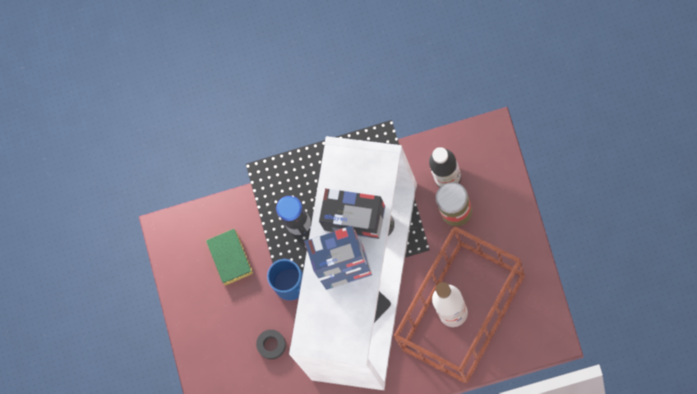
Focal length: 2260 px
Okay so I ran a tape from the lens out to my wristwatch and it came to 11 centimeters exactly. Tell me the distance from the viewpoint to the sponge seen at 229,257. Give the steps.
True size: about 10.6 cm
Edges: (220, 234), (238, 279)
Size in the image = sqrt((238 - 220)^2 + (279 - 234)^2) = 48 px
Depth = focal length * true size / size in the image = 2260 * 10.6 / 48 = 499.1 cm
